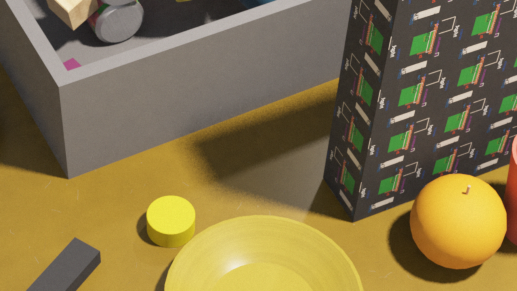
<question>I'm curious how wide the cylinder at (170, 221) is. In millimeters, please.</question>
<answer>41</answer>
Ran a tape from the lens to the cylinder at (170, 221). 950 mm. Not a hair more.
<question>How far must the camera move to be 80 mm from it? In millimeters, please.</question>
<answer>870</answer>
